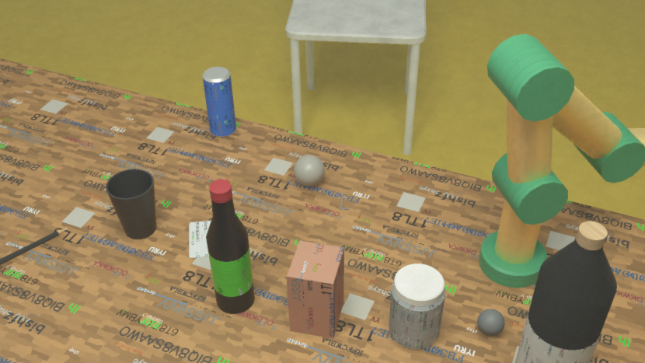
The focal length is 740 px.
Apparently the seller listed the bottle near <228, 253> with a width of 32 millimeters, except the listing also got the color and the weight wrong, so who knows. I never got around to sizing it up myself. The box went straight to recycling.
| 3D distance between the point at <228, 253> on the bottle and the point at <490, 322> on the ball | 390 millimeters. |
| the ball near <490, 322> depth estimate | 1072 millimeters. |
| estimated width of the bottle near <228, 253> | 59 millimeters. |
